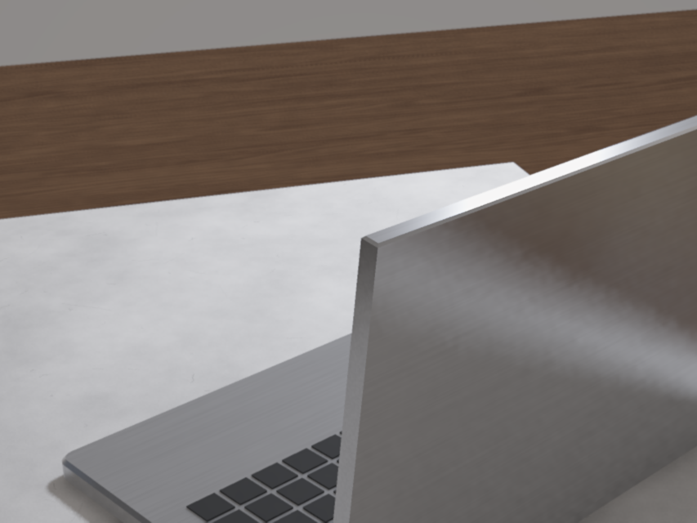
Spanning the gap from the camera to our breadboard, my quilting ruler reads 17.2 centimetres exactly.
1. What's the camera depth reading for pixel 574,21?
approximately 532 centimetres
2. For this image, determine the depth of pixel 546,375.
approximately 51.5 centimetres
